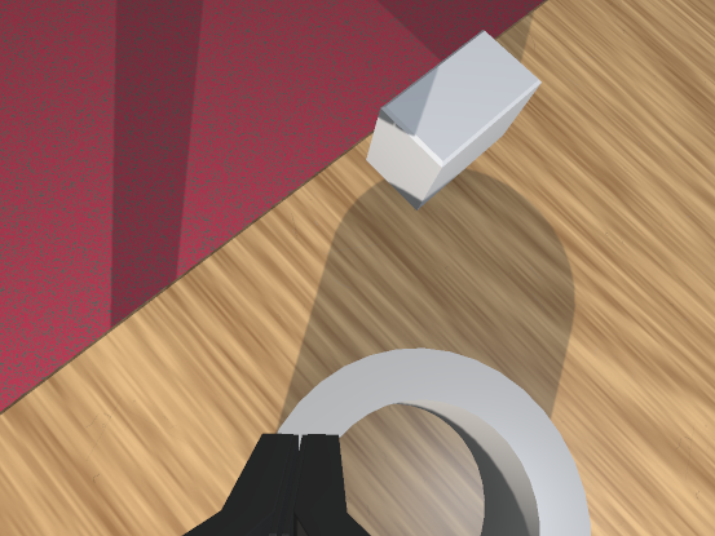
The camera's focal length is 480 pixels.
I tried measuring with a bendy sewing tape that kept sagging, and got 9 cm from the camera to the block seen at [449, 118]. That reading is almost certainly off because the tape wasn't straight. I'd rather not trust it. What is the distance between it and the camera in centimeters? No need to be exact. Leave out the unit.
20

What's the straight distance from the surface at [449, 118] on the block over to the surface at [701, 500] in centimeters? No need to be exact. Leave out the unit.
20

